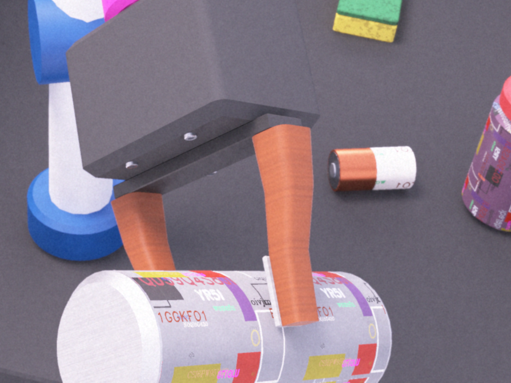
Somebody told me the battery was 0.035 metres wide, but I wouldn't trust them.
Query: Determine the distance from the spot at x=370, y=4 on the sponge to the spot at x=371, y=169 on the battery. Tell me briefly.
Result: Estimated: 0.238 metres.
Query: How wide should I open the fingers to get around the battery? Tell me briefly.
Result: Probably around 0.032 metres.
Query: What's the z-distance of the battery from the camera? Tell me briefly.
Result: Somewhere near 0.807 metres.
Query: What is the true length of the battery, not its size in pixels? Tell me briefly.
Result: 0.067 metres or so.
